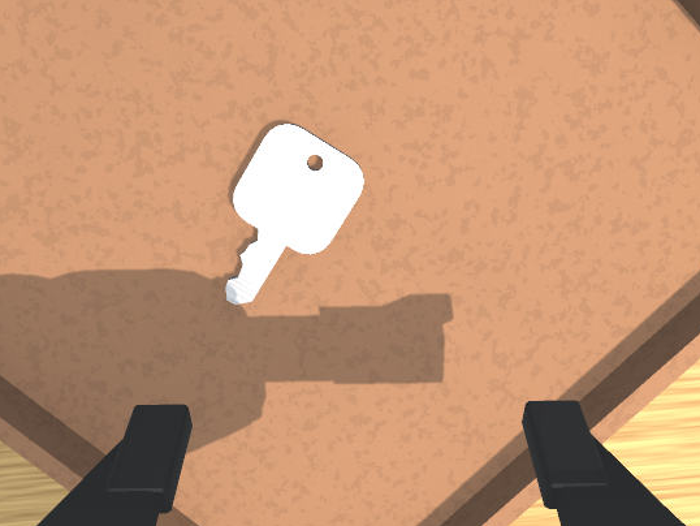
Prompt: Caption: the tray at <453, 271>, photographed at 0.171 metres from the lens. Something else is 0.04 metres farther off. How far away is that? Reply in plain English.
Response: Going by the figure you gave, it's 0.211 metres.

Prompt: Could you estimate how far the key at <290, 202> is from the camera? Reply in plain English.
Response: That's 0.162 metres.

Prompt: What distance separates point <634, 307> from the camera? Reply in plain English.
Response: That's 0.174 metres.

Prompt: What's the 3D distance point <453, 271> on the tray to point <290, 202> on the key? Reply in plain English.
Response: 0.045 metres

